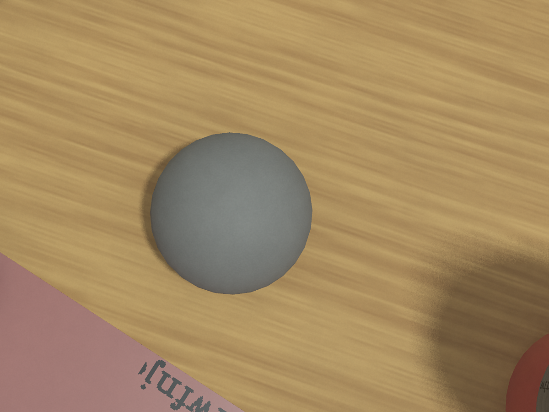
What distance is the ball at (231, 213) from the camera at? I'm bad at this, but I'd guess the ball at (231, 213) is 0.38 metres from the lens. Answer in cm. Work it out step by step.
Actual size ≈ 6.4 cm
Opposite edges: (162, 172), (299, 254)
Size in the image = √((299 − 162)² + (254 − 172)²) = 160 px
Focal length ≈ 770 px
Distance from the camera = focal length × actual size / size in the image = 770 × 6.4 / 160 = 30.8 cm
